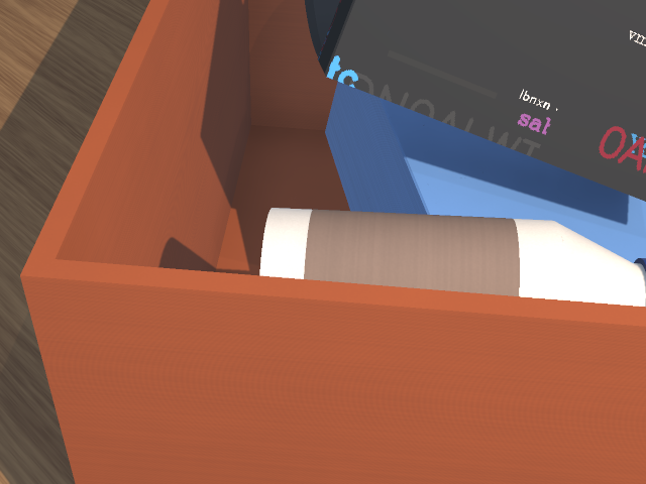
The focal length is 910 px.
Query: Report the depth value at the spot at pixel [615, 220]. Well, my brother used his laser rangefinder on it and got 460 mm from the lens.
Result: 460 mm
